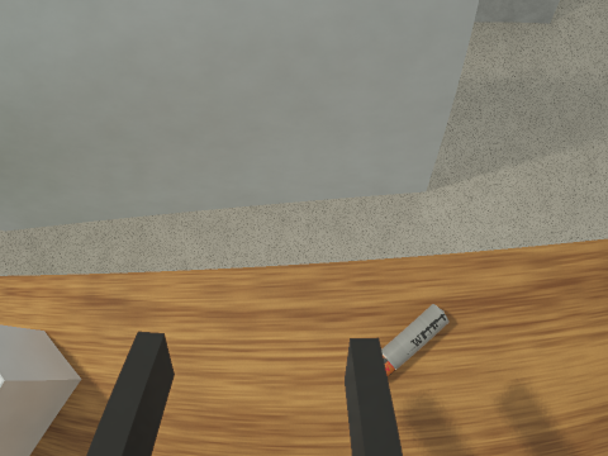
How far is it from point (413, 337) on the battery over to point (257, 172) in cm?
around 79.3 cm

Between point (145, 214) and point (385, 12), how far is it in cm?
around 97.7 cm

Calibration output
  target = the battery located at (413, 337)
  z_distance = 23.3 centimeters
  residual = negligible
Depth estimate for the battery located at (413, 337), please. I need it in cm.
23.3 cm

